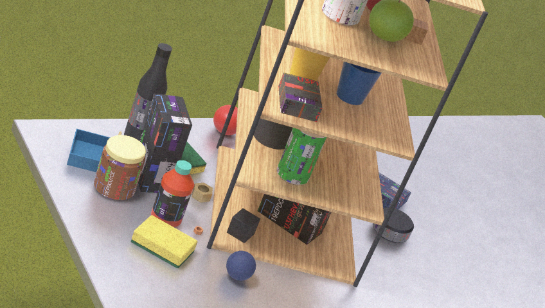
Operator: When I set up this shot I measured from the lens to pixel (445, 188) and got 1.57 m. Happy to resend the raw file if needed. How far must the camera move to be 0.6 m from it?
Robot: 0.97 m.
